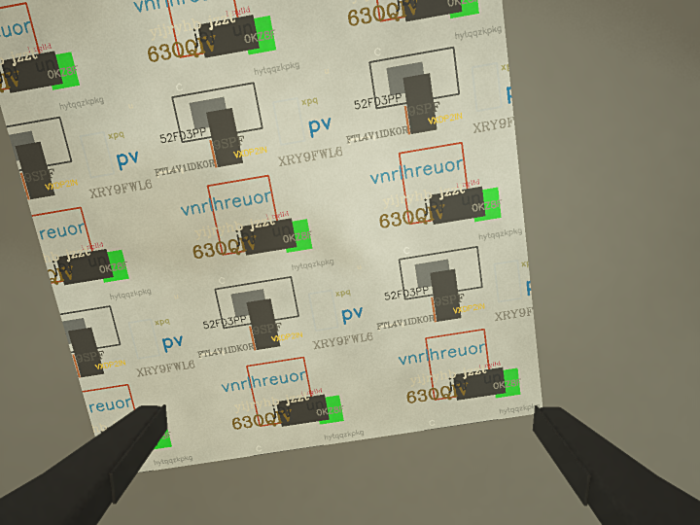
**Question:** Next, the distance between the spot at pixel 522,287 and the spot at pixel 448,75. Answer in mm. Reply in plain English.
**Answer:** About 96 mm apart.

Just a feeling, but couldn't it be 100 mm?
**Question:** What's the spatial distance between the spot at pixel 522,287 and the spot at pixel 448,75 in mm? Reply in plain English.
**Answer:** That's roughly 96 mm.

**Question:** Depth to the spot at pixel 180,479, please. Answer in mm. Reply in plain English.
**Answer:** It's 227 mm away.

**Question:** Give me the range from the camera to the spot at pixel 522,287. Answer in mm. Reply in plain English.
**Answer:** Maybe 208 mm.

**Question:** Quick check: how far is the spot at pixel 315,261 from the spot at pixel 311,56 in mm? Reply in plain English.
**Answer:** I get 85 mm.

